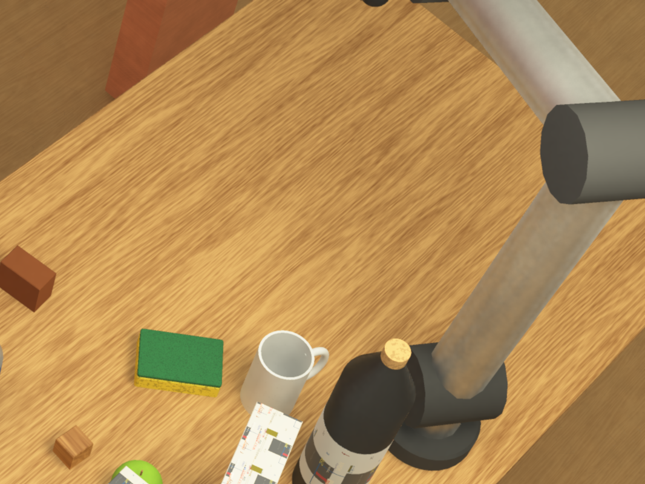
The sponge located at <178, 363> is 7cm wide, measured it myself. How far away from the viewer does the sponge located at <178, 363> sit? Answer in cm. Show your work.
Actual span ≈ 7.0 cm (from the question)
Opposite edges: (175, 391), (183, 334)
Span in pixels = √((183 − 175)² + (391 − 334)²) = 58 px
Focal length ≈ 1900 px
Depth = focal length × actual span ÷ span in pixels = 1900 × 7.0 ÷ 58 = 229.3 cm
